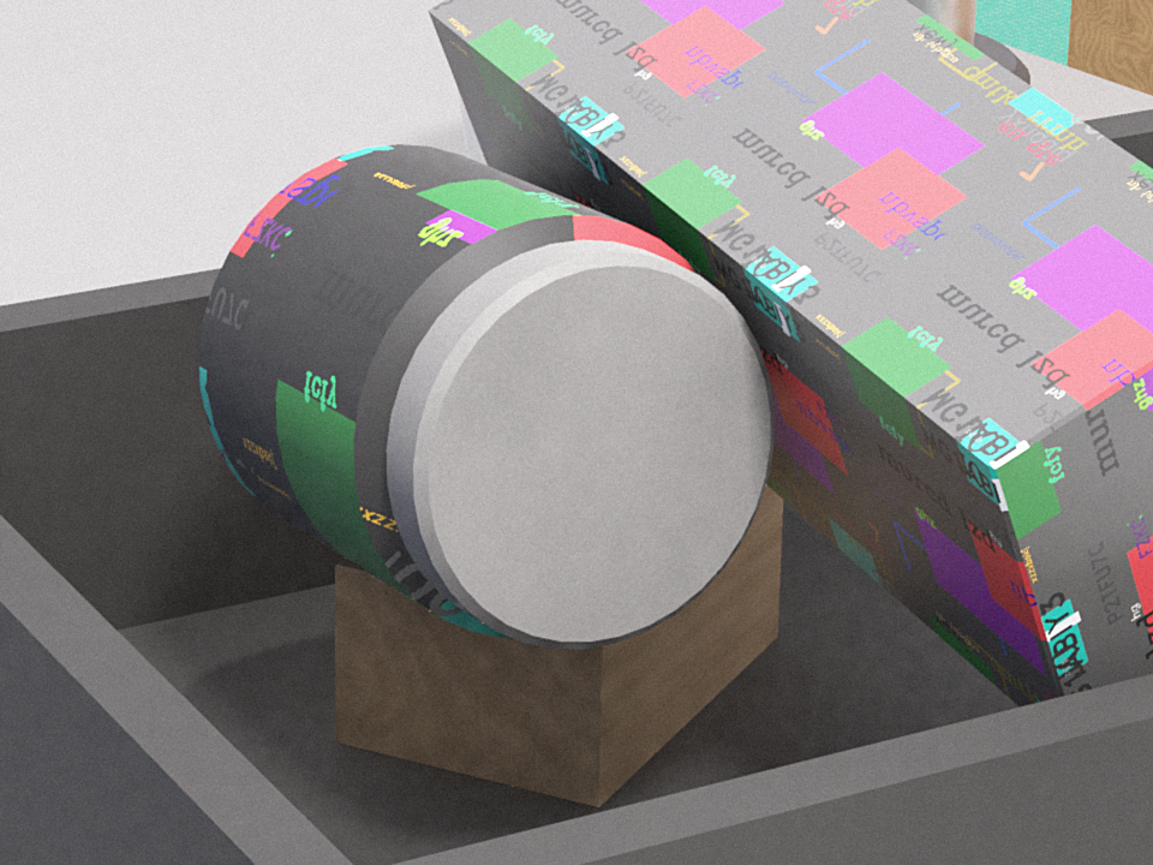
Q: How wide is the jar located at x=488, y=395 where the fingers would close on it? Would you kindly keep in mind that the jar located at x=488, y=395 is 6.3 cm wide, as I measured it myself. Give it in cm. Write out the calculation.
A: Actual span = 6.3 cm (given)
Answer: 6.3 cm
